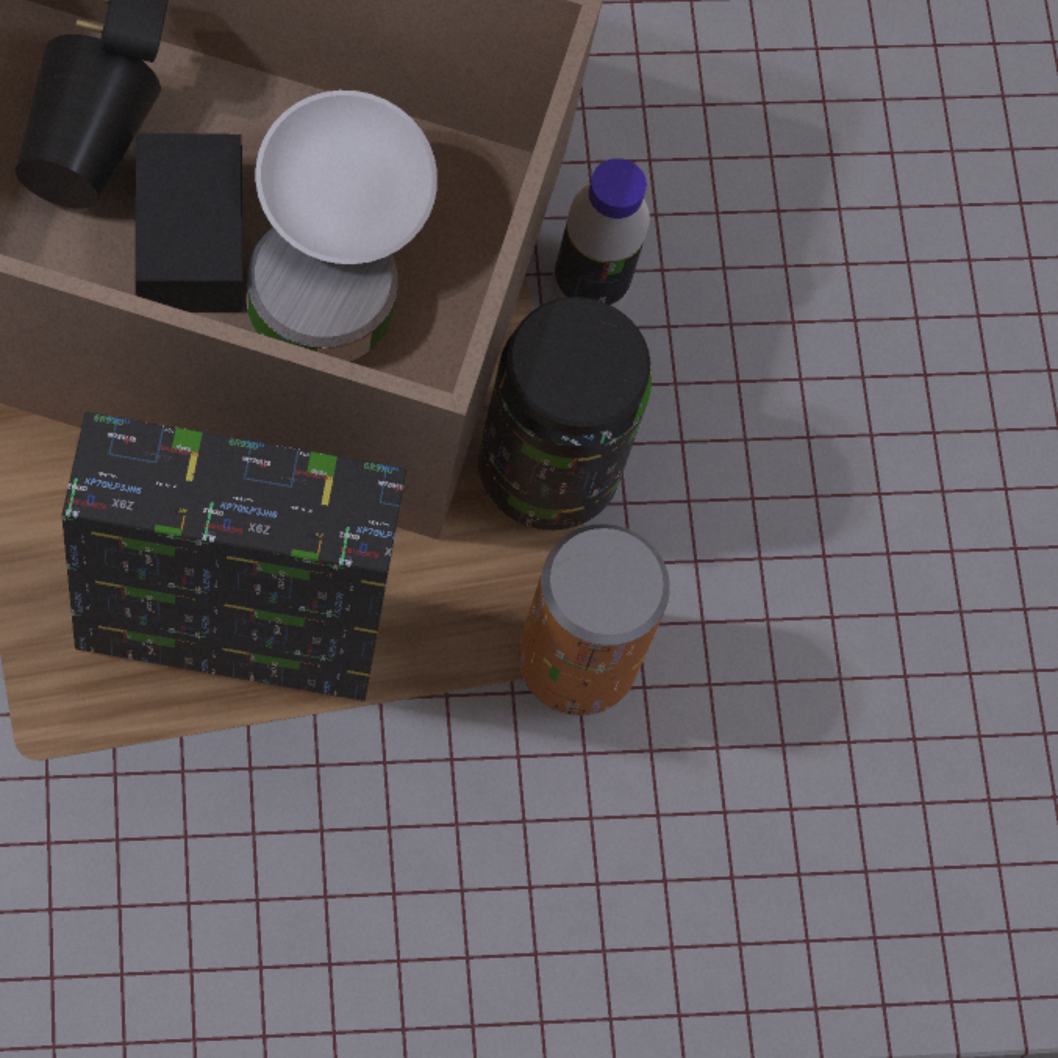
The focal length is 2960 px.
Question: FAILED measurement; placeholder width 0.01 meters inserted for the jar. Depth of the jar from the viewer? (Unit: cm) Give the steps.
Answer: True size ~ 7.7 cm
Opposite edges: (492, 395), (636, 431)
Size in pixels = sqrt((636 - 492)**2 + (431 - 395)**2) = 148 px
Distance from the camera = focal length * true size / size in pixels = 2960 * 7.7 / 148 = 154.0 cm
